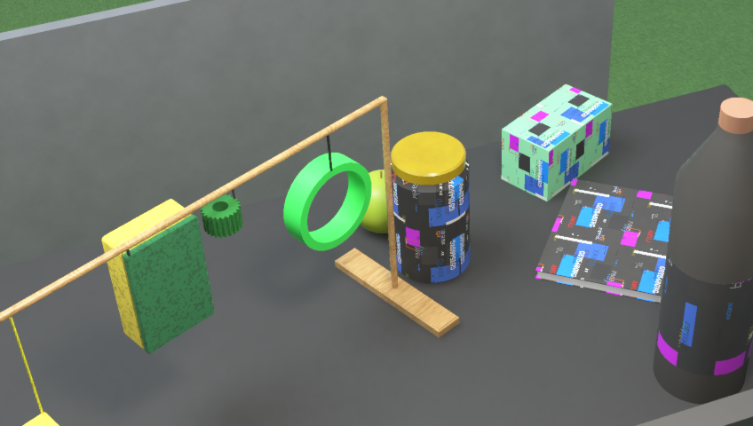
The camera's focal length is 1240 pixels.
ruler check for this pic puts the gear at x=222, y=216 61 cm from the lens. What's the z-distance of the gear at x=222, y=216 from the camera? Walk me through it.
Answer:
Distance ≈ 61.0 cm (as stated)
There's nothing to calculate: the depth is 61.0 cm.
